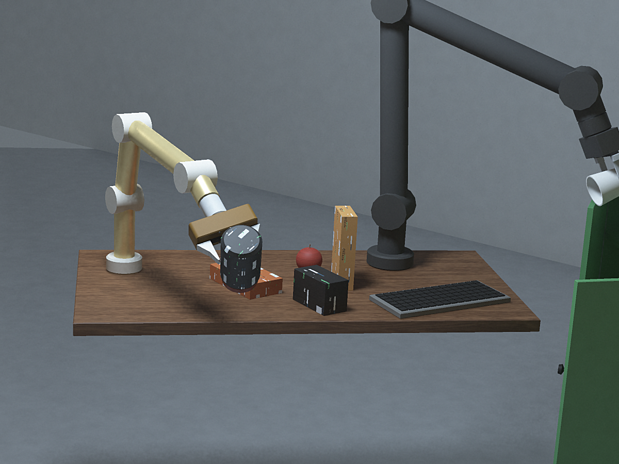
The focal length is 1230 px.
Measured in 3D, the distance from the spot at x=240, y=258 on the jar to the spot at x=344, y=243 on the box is 49 centimetres.
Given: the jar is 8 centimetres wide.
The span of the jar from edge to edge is 8 centimetres.
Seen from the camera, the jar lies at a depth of 238 centimetres.
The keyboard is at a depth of 278 centimetres.
